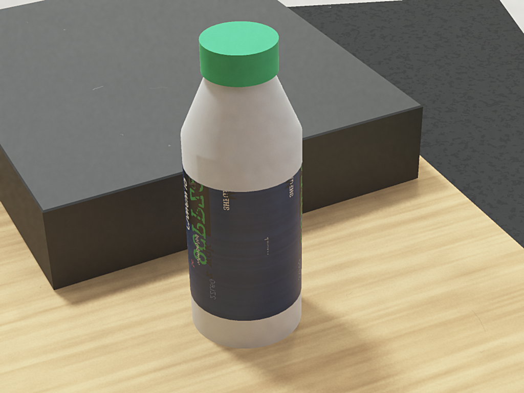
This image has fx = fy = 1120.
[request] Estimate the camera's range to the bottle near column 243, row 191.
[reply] ~43 cm
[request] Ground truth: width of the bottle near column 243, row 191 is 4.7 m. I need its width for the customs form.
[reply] That 4.7 m doesn't fit this picture. I'd estimate 4.7 cm.
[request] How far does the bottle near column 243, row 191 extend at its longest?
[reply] ~13.7 cm
